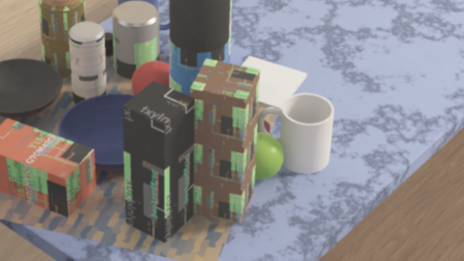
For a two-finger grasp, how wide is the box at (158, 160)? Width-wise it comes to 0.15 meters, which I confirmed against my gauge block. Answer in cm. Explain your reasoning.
Actual span ≈ 15.0 cm (your figure)
Answer: 15.0 cm
